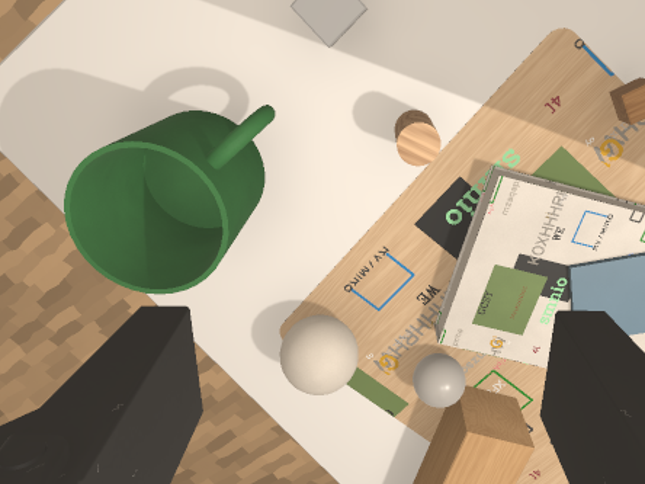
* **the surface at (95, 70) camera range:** 34.6 centimeters.
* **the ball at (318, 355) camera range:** 35.4 centimeters.
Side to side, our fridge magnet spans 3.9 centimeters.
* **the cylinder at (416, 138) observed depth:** 29.6 centimeters.
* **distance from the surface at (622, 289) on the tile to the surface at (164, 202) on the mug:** 32 centimeters.
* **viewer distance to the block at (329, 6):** 28.7 centimeters.
